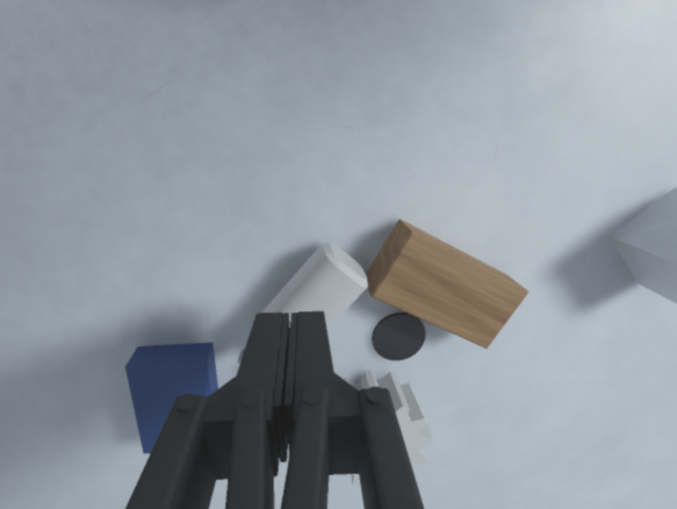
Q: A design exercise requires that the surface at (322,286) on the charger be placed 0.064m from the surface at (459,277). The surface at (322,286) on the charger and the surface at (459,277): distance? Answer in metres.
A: 0.056
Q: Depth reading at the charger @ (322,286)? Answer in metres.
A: 0.148
